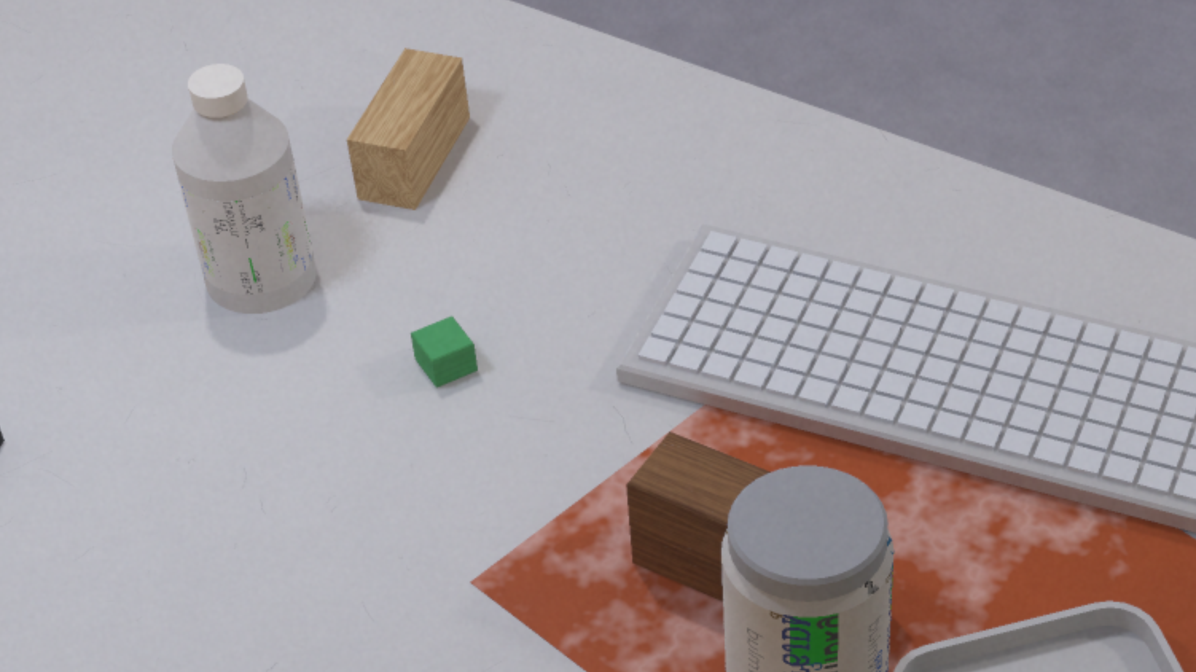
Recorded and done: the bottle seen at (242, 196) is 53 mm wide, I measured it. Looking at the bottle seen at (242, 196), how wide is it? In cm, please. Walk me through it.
Actual size = 5.3 cm (given)
There's nothing to calculate: the width is 5.3 cm.
